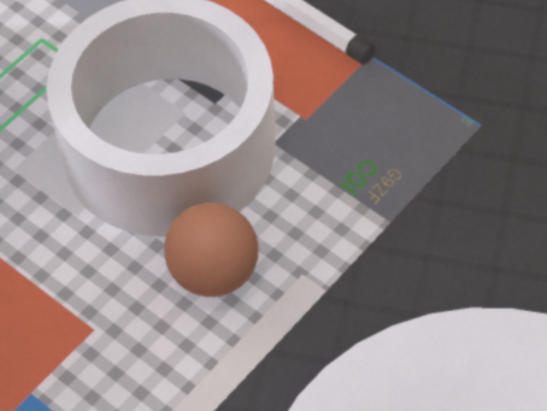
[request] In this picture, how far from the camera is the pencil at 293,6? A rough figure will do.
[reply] 0.78 m, roughly.
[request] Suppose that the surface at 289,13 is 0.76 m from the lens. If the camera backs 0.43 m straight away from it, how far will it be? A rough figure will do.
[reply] That would be 1.19 m.
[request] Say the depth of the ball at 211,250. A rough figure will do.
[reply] The depth is 0.66 m.
